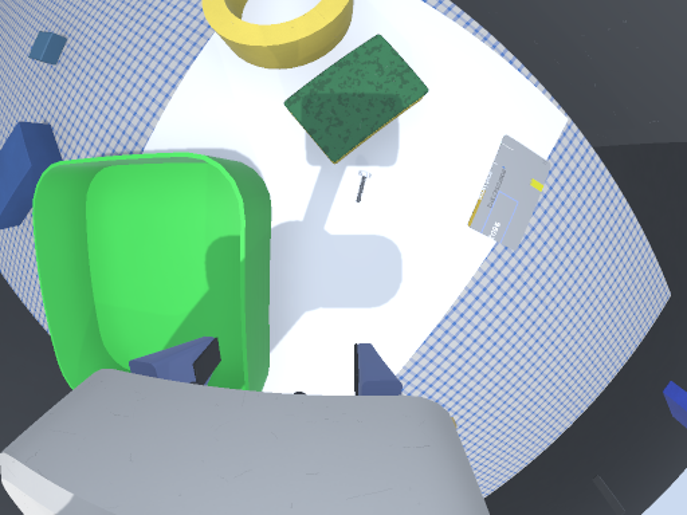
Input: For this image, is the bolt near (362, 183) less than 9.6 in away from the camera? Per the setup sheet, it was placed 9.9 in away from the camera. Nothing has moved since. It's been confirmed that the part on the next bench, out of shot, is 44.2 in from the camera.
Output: no
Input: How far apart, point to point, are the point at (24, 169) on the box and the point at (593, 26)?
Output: 33.8 in
